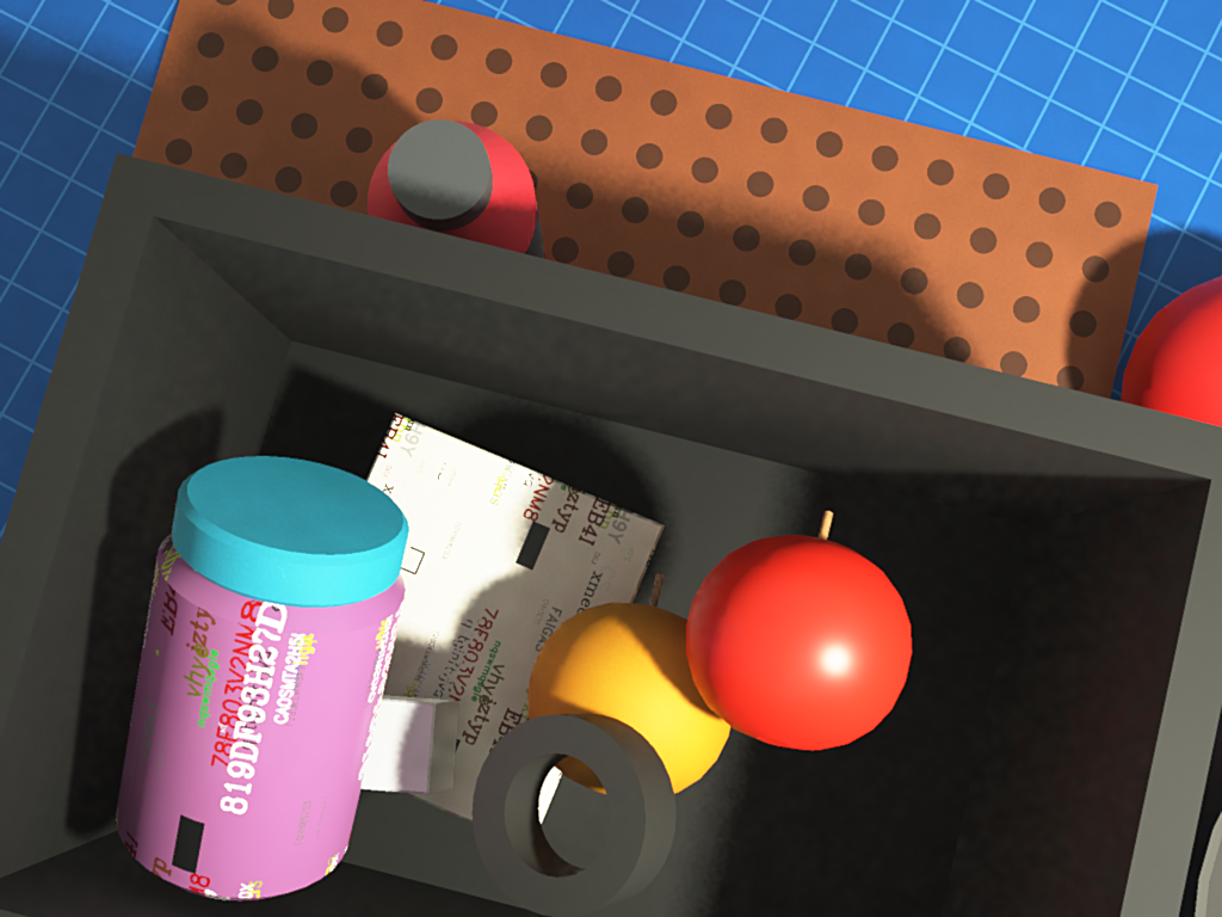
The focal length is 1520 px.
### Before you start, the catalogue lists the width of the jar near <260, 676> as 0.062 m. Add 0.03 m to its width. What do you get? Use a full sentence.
Going by the figure you gave, it's 0.092 m.

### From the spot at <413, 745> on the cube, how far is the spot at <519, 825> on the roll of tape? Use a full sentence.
As the crow flies, the spot at <413, 745> on the cube to the spot at <519, 825> on the roll of tape is 0.048 m.

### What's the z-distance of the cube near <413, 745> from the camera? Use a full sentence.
The scene depth at the cube near <413, 745> is 0.444 m.

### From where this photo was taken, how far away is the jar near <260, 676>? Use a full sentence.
Measured from the camera, the jar near <260, 676> is 0.376 m away.

